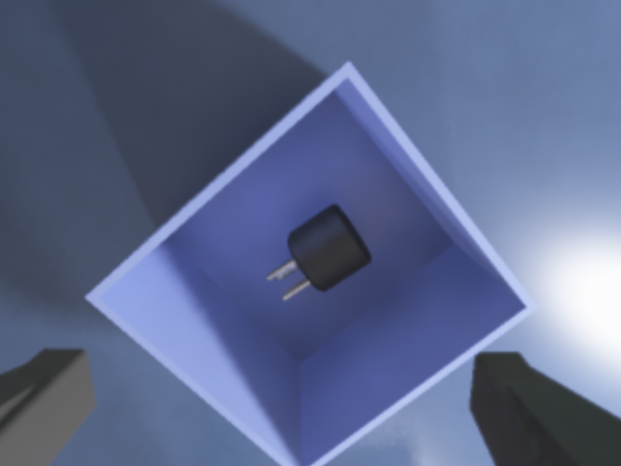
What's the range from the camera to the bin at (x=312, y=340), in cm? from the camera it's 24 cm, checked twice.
24 cm

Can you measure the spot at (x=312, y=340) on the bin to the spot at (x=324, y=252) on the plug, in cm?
7.5 cm

